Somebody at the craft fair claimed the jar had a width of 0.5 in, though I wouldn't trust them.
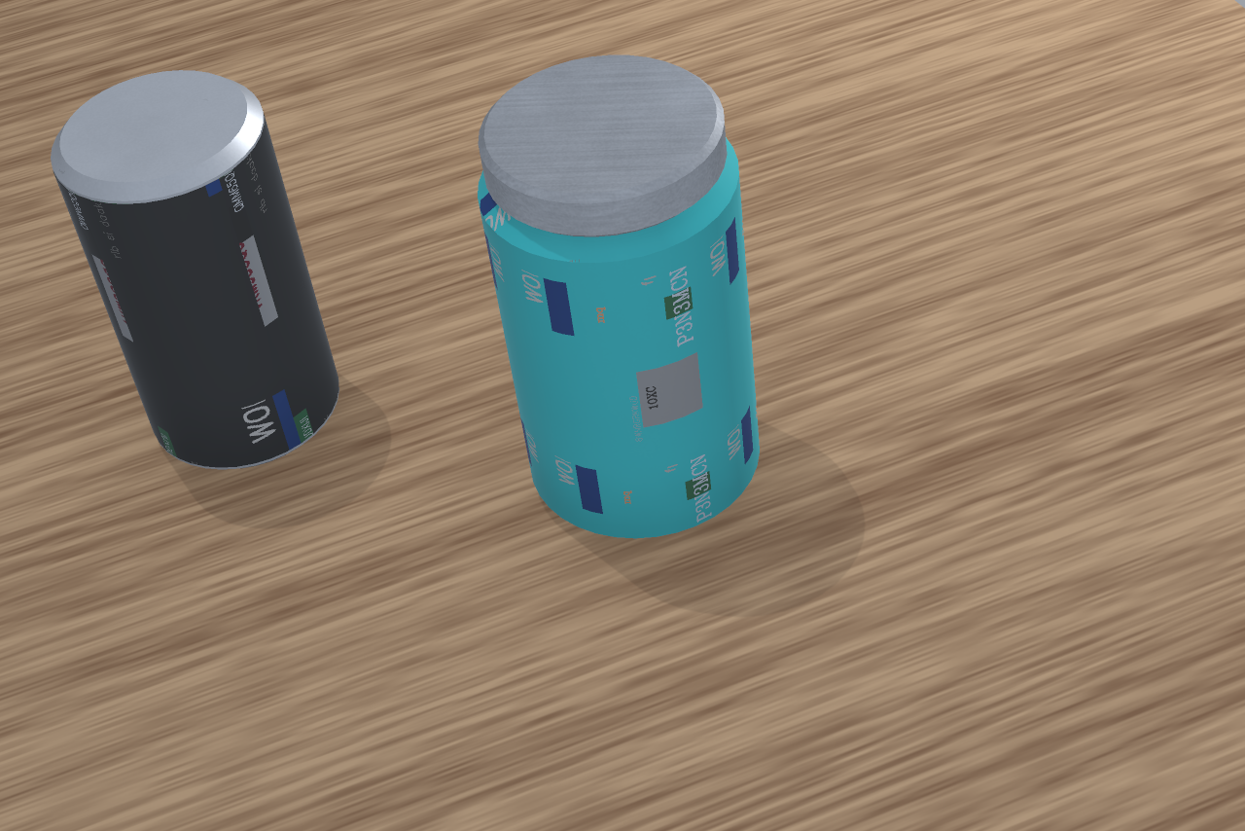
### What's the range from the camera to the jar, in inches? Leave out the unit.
20.7

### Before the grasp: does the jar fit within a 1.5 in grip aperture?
No.

